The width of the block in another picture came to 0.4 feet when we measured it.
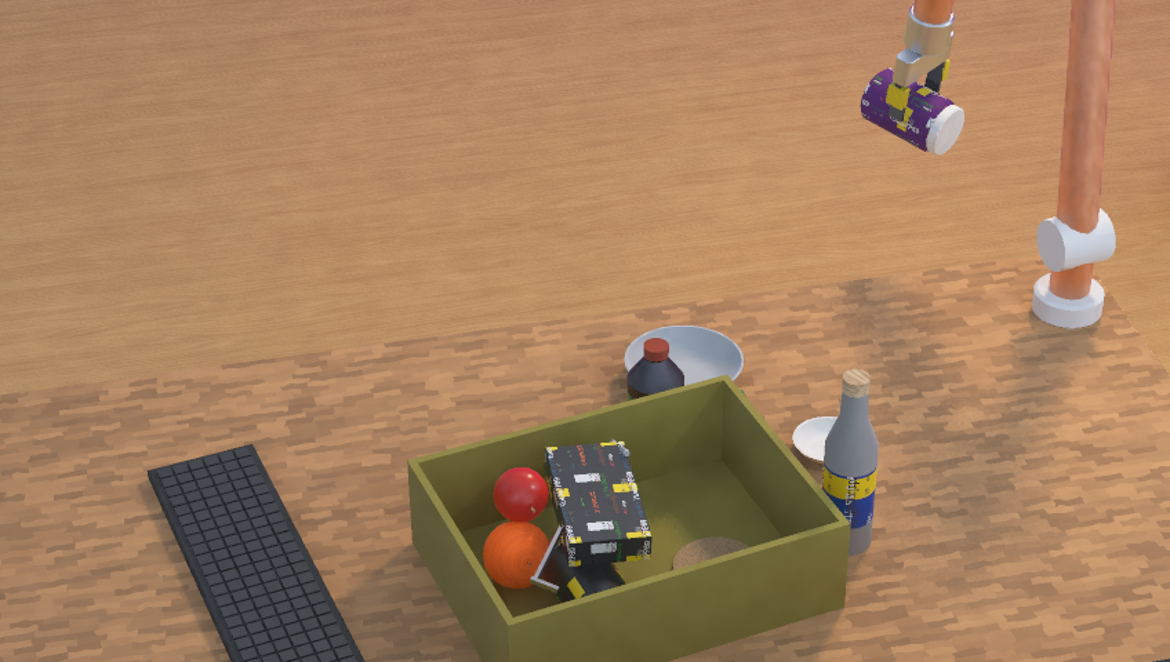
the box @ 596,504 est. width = 0.3 feet
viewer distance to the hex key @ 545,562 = 8.6 feet
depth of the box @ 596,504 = 8.8 feet
